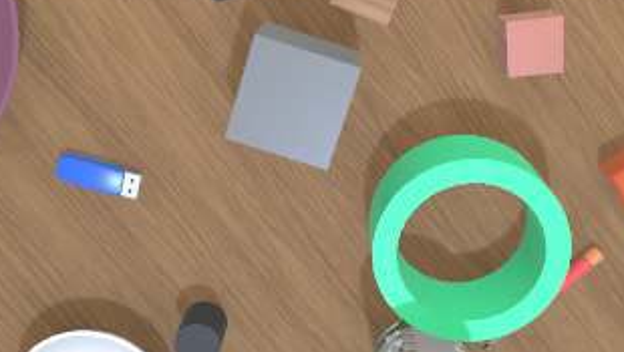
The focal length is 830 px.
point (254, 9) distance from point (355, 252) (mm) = 148
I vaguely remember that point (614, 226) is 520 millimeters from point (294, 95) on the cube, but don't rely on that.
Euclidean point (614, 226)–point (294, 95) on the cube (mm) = 203
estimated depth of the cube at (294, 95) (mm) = 396
